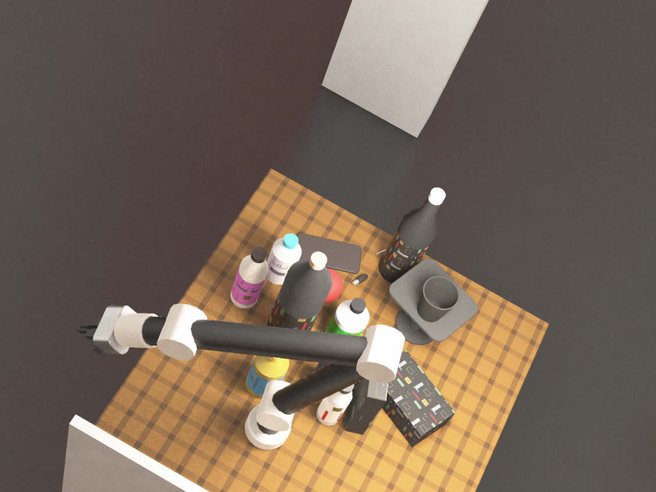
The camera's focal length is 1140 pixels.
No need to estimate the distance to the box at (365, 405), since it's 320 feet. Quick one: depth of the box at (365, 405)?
It looks closer to 7 feet, so I'd double-check that 320 feet.

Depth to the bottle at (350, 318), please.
Roughly 7.4 feet.

